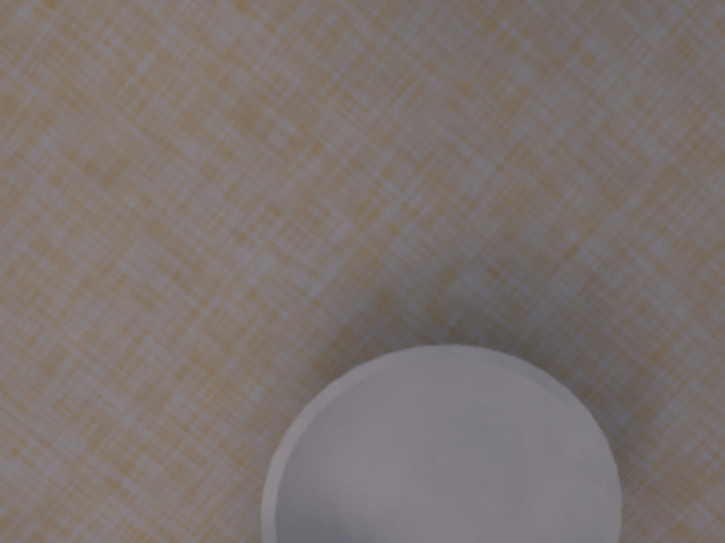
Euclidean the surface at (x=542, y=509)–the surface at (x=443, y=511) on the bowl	2.3 centimeters
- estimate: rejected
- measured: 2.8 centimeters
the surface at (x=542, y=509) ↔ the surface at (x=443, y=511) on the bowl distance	2.8 centimeters
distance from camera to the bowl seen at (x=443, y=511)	21.7 centimeters
